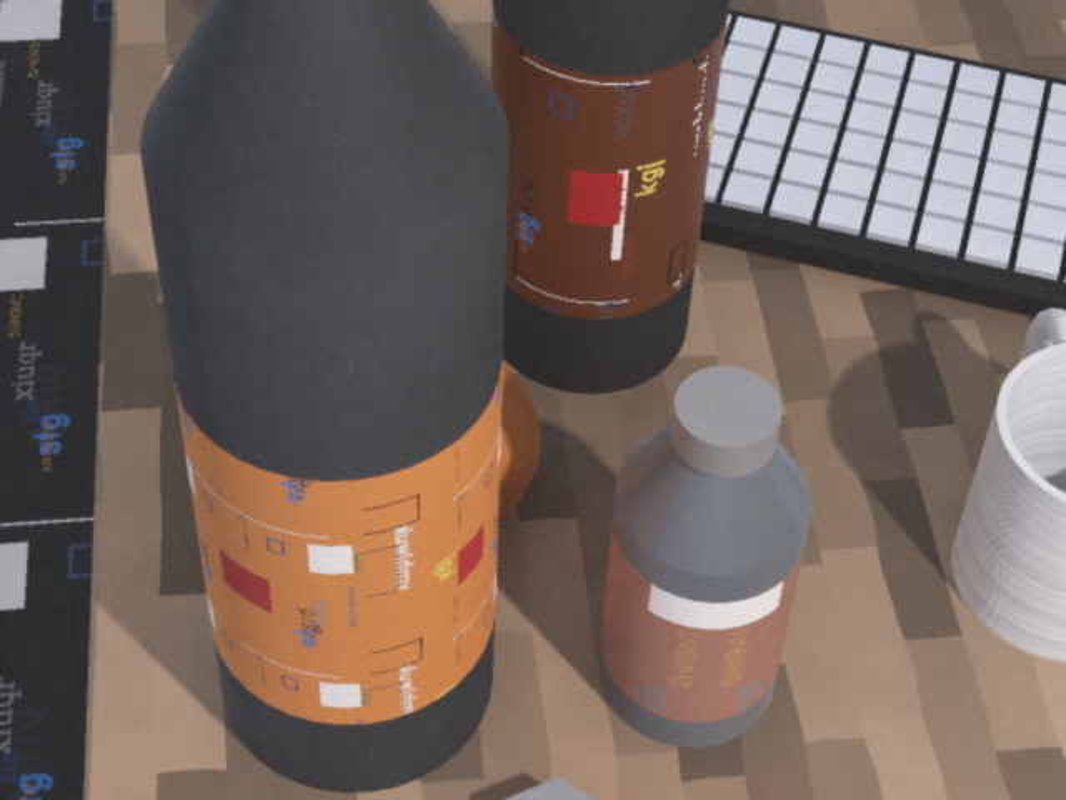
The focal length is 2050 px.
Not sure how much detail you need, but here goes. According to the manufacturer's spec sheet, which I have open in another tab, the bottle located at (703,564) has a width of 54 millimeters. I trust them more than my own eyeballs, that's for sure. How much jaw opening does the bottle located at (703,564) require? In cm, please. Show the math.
Real span ≈ 5.4 cm (given)
Answer: 5.4 cm
